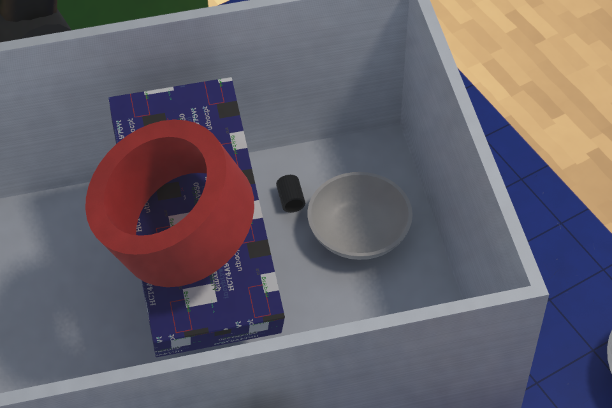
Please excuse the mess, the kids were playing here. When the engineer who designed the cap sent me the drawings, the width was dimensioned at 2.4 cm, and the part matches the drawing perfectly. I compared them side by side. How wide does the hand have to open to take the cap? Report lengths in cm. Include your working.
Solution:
Physical span ≈ 2.4 cm (from the question)
No estimate is needed, so the answer is 2.4 cm.
